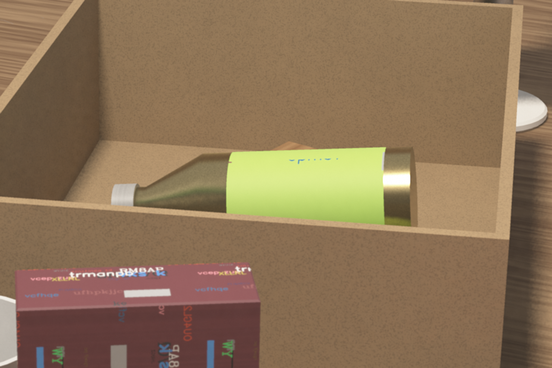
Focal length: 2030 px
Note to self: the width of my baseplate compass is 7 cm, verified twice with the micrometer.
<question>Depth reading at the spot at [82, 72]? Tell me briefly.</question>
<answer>Maybe 138 cm.</answer>
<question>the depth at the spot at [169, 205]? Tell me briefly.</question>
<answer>It's roughly 118 cm from the lens.</answer>
